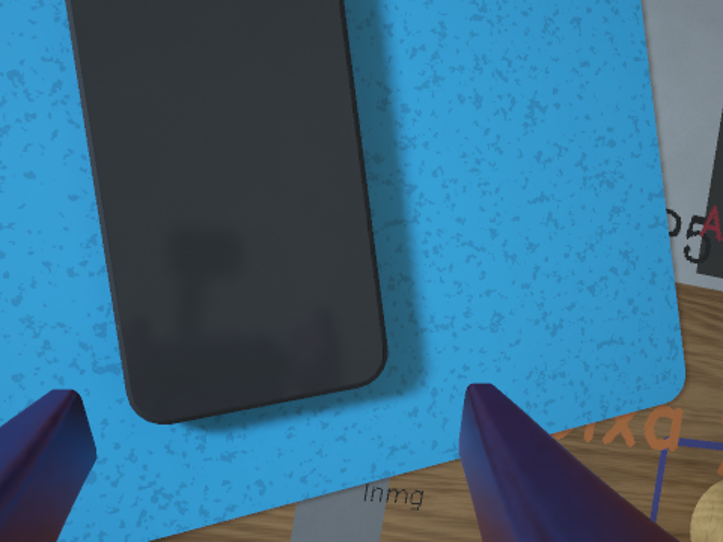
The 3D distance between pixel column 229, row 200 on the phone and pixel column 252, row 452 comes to 71 mm.
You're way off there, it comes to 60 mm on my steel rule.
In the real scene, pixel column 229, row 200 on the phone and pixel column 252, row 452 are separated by 60 mm, point to point.
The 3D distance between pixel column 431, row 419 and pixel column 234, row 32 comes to 105 mm.
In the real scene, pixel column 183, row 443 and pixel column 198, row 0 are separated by 100 mm, point to point.
